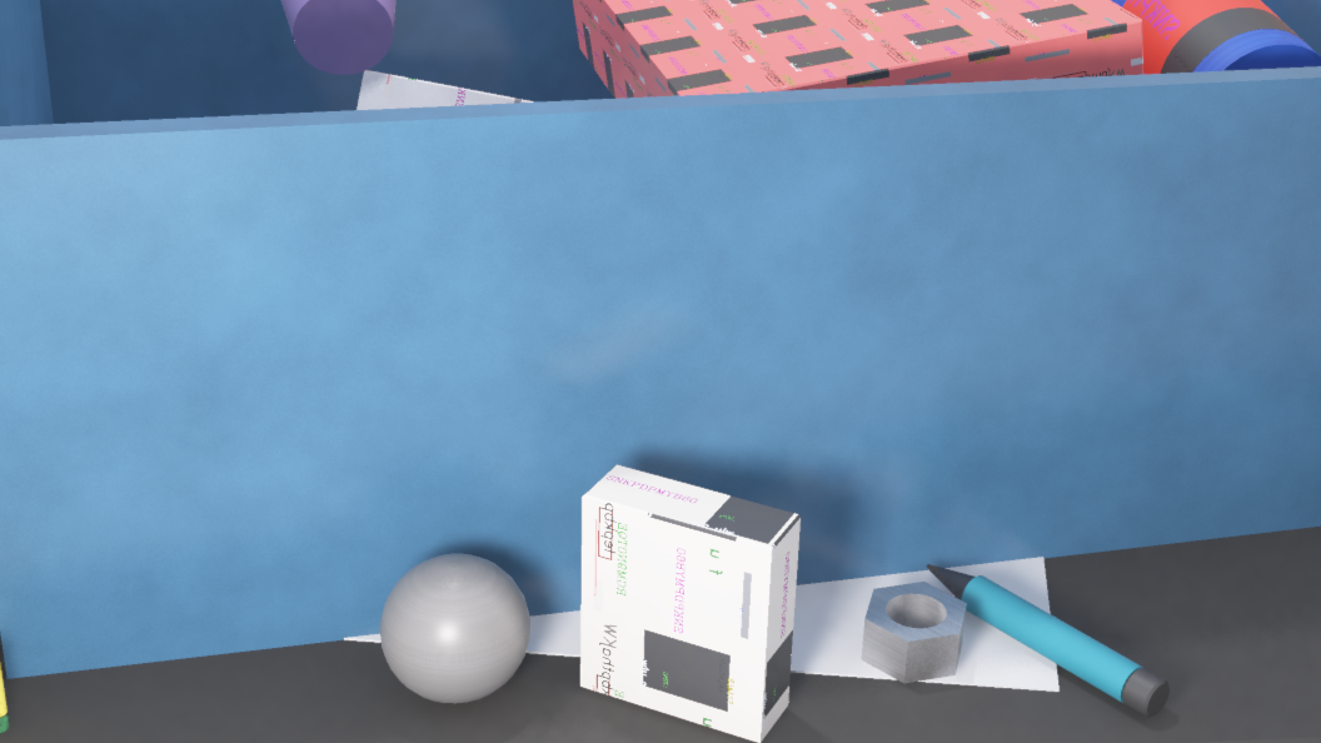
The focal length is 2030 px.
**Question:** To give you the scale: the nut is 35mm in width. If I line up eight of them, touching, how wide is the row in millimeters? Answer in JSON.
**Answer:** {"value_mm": 280}

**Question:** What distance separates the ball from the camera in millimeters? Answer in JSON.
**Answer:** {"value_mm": 677}

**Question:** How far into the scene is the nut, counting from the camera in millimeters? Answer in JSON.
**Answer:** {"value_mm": 727}

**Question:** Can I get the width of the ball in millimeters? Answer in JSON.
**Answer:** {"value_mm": 50}

